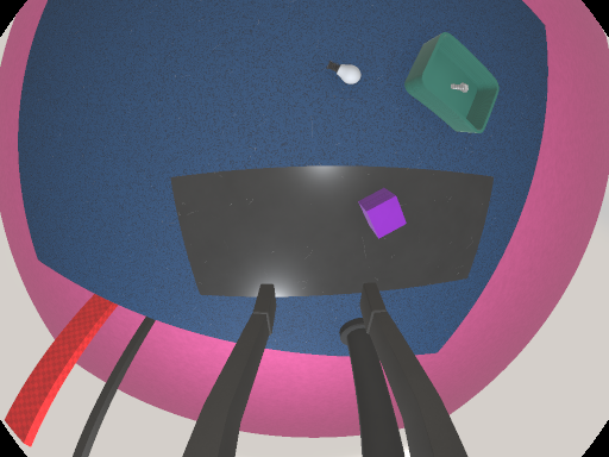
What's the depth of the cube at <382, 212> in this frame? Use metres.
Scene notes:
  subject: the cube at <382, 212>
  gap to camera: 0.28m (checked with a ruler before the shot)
0.28
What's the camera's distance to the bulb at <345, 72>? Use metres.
0.227
